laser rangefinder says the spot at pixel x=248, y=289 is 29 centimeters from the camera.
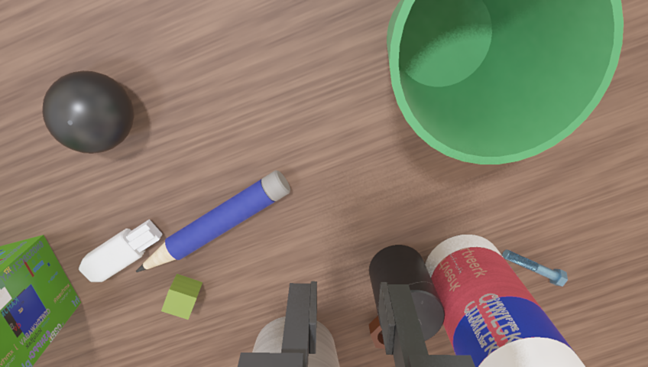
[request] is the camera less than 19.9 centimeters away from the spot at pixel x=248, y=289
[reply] No
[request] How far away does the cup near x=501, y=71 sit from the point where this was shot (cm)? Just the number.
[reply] 22
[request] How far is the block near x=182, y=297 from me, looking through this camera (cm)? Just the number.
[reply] 27.1
